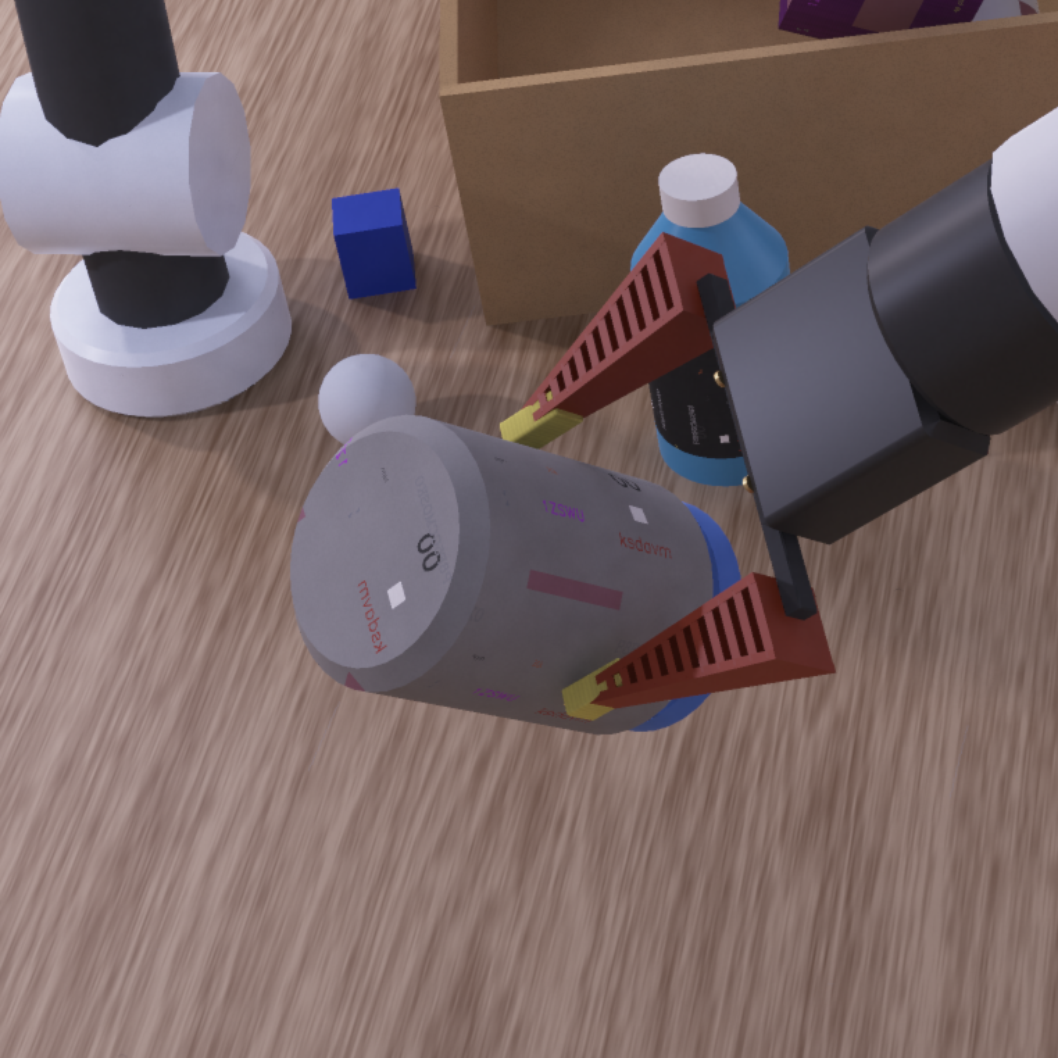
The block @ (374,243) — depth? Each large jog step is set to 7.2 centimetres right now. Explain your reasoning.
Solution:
Physical size ≈ 3.1 cm
Opposite edges: (338, 249), (408, 238)
Size in pixels = sqrt((408 - 338)^2 + (249 - 238)^2) = 71 px
Focal length ≈ 3050 px
Depth = focal length * physical size / size in pixels = 3050 * 3.1 / 71 = 133.2 cm
